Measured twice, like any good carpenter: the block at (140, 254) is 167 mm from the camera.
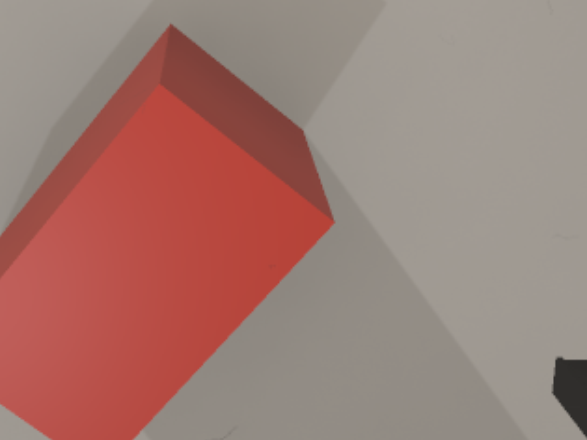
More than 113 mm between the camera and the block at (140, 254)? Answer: Yes.
